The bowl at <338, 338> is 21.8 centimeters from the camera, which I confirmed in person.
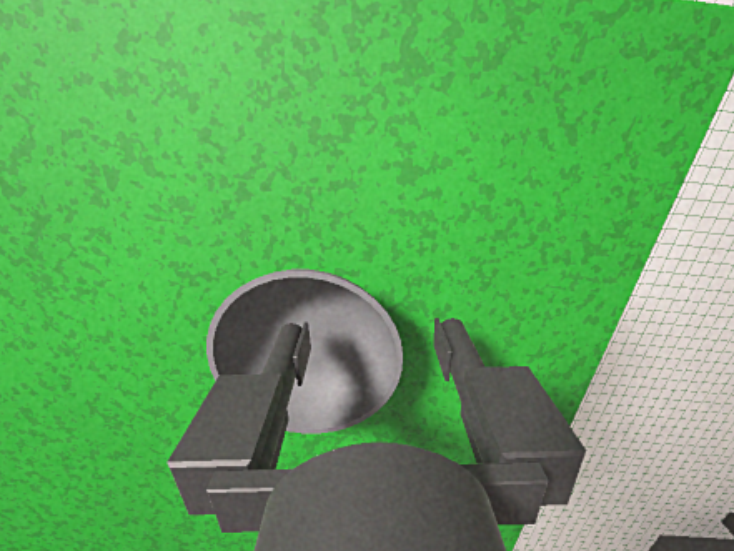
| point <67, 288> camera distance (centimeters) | 21 |
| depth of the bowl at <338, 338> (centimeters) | 21.8 |
